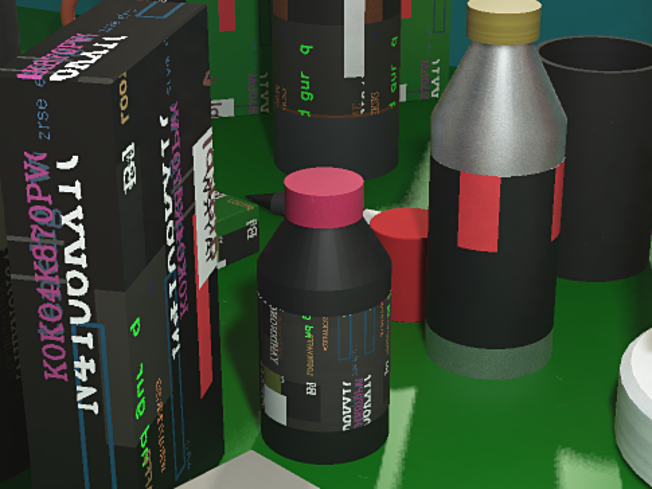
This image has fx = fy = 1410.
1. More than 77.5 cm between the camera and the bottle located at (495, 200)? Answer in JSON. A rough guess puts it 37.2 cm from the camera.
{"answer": false}
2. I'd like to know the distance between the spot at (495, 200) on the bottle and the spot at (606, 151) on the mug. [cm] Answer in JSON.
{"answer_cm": 11.9}
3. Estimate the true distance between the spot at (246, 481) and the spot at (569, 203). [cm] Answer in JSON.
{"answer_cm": 28.9}
